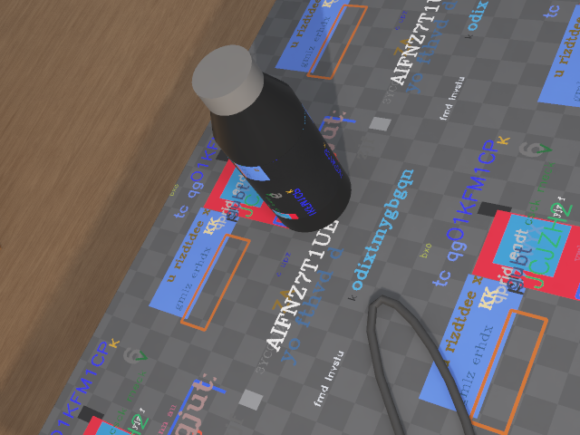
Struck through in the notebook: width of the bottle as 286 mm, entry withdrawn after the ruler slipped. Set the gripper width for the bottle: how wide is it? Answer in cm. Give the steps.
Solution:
Depth ≈ 41.6 cm
Edges: (236, 165), (306, 109)
Span in the image = √((306 − 236)² + (165 − 109)²) = 90 px
Focal length ≈ 870 px
True span = depth × span in the image ÷ focal length = 41.6 × 90 ÷ 870 = 4.3 cm
